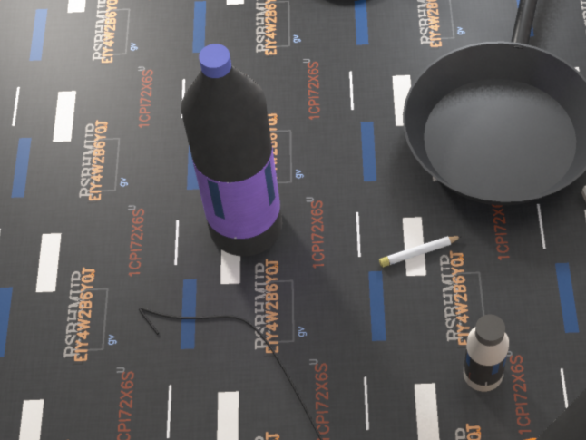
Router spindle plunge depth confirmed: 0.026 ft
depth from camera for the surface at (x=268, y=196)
Roughly 4.4 ft.

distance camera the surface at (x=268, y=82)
Depth: 5.1 ft.

